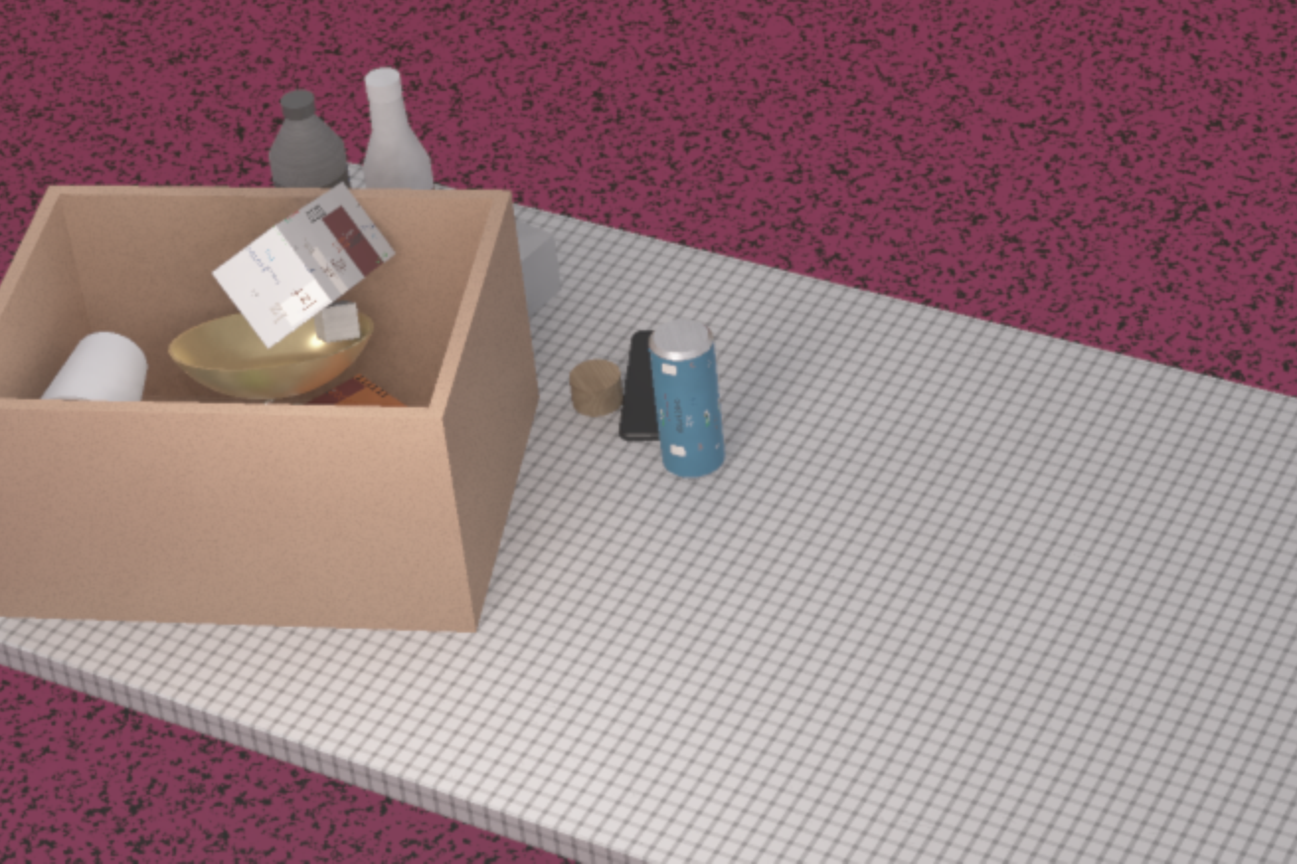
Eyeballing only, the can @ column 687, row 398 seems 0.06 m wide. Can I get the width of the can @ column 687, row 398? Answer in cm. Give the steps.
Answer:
Distance ~ 281.9 cm
Edge pixels: (657, 402), (718, 395)
Size in the image = sqrt((718 - 657)**2 + (402 - 395)**2) = 61 px
Focal length ~ 3430 px
True size = distance * size in the image / focal length = 281.9 * 61 / 3430 = 5.0 cm
